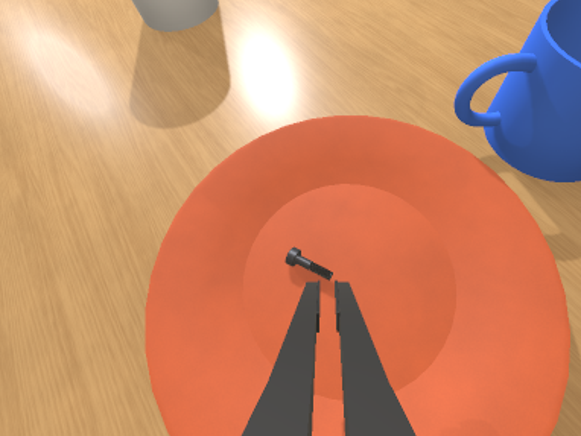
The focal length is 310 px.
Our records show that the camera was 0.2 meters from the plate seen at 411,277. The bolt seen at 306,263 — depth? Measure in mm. 207 mm.
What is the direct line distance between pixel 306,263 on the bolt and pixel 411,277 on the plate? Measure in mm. 71 mm.
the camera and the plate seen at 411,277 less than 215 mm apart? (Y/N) Y.
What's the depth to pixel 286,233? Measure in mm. 229 mm.
